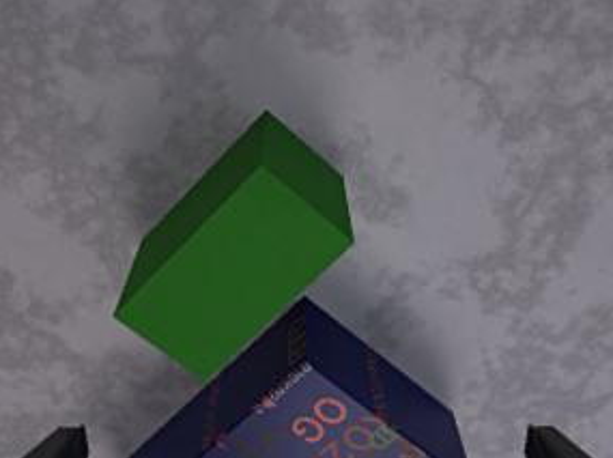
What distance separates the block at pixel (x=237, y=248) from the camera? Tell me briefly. It's 0.182 metres away.
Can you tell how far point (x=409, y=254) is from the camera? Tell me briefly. I'd say 0.231 metres.
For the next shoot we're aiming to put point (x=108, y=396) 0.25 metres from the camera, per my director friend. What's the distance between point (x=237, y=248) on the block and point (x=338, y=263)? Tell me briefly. approx 0.057 metres
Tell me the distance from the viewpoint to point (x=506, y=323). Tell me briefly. Somewhere near 0.244 metres.
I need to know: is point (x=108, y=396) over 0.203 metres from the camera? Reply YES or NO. YES.
